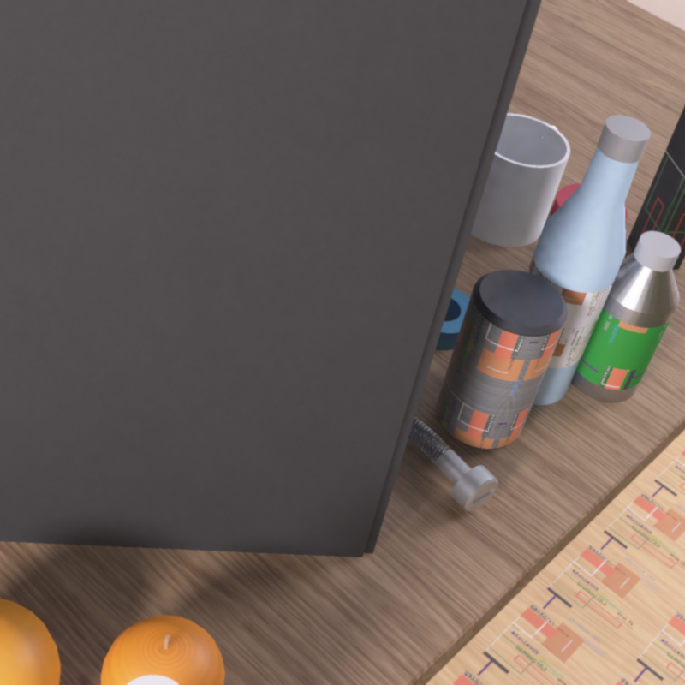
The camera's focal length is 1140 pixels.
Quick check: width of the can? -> 64 mm
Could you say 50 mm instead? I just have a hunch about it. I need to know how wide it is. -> 64 mm
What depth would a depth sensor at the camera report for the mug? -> 966 mm
